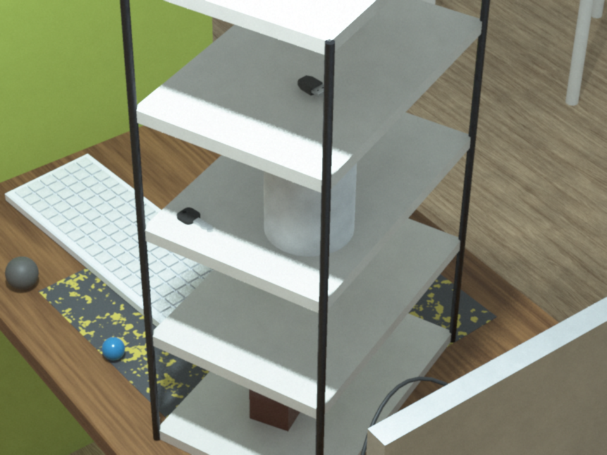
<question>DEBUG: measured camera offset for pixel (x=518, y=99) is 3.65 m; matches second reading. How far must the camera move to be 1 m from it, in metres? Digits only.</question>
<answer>2.65</answer>
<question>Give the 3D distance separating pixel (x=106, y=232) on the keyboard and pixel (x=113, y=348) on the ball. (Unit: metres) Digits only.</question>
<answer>0.23</answer>
